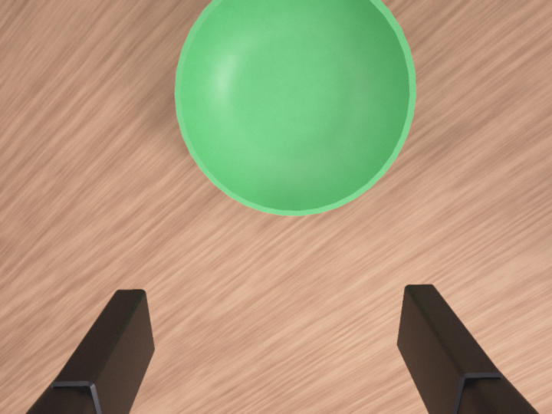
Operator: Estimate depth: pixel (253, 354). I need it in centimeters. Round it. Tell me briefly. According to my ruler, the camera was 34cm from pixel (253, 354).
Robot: It's 34cm away.
